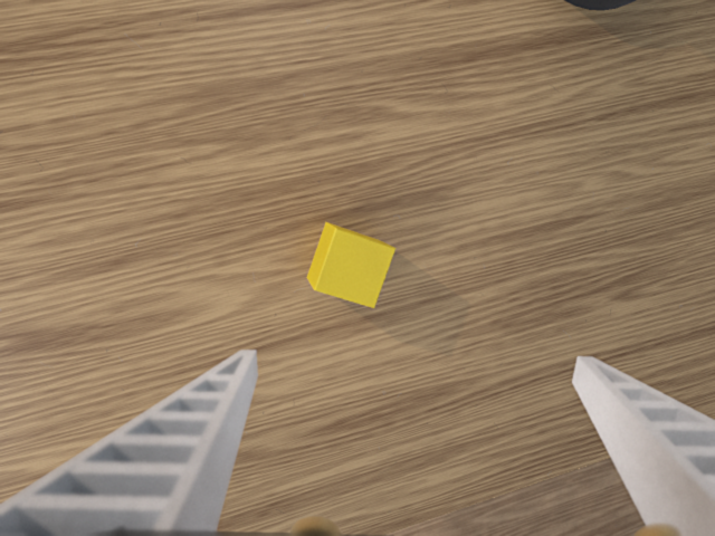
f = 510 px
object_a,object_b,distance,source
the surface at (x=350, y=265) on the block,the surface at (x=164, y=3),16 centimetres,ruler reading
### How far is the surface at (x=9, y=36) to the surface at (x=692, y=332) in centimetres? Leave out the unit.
44.9

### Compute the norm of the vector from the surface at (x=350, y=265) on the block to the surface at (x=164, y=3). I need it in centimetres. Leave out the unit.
16

